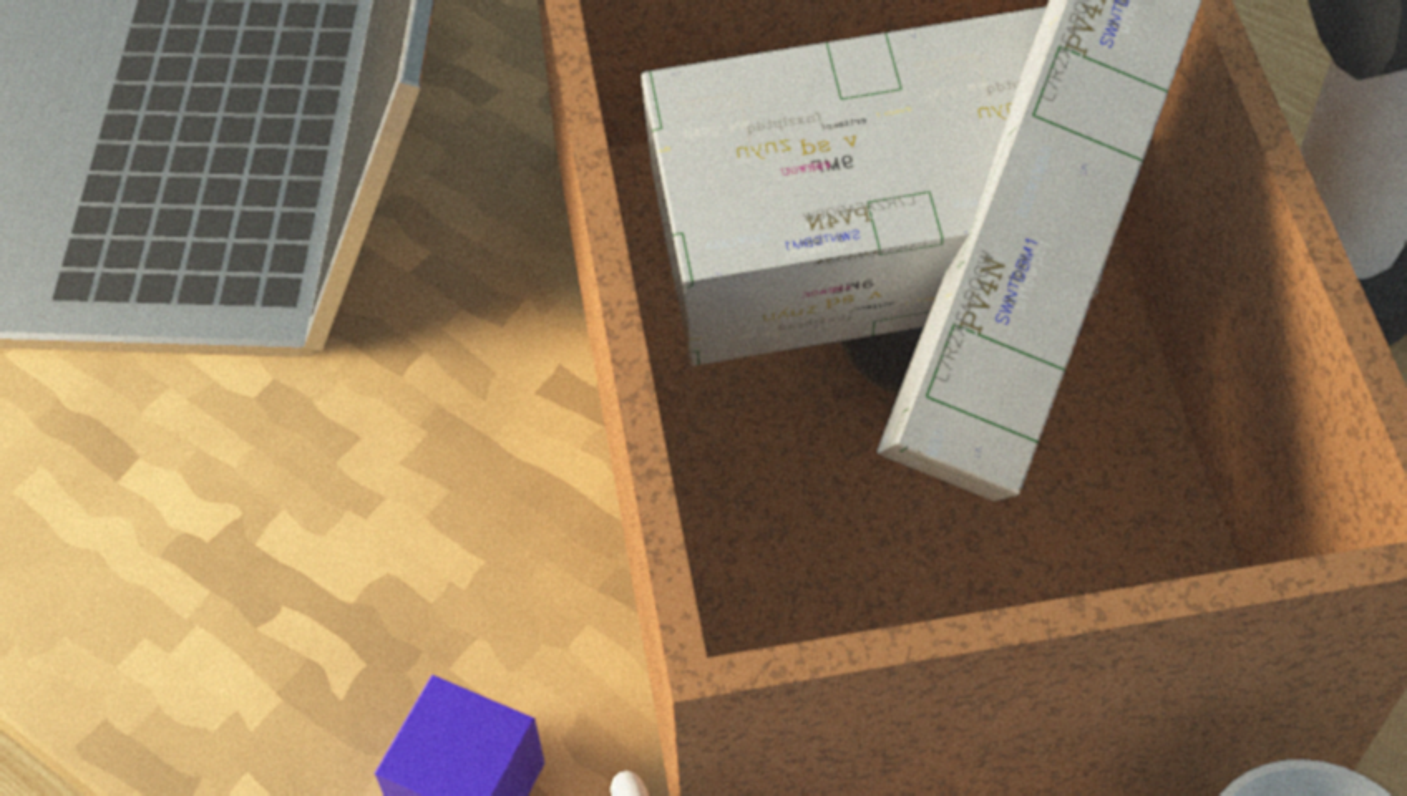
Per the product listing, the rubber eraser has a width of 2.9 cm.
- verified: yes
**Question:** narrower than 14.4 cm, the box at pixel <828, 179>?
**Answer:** Yes

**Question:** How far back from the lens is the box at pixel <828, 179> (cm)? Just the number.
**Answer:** 71.3

